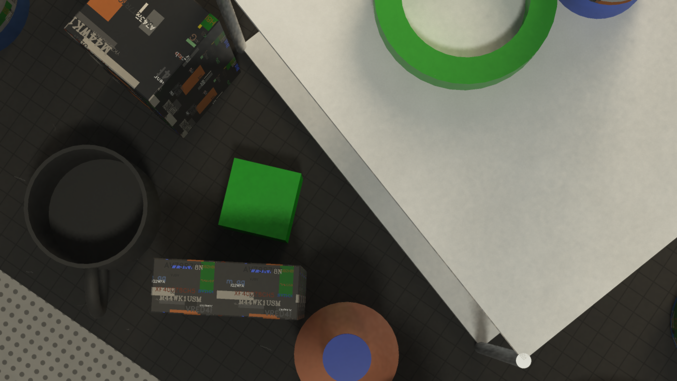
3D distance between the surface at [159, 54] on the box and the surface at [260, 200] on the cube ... 181 millimeters
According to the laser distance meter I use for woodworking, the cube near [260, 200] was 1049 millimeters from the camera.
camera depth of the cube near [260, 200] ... 1049 millimeters
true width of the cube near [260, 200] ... 53 millimeters
